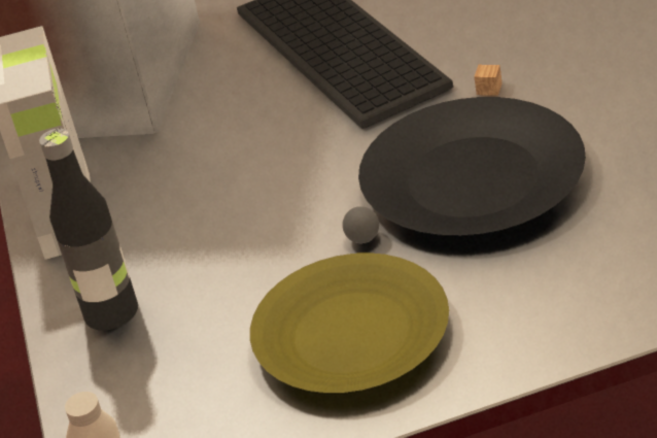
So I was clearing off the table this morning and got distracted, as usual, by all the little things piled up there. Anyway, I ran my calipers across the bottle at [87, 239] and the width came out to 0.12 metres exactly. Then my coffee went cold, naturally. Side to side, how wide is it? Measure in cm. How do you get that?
True size ≈ 12.0 cm (from the question)
Answer: 12.0 cm
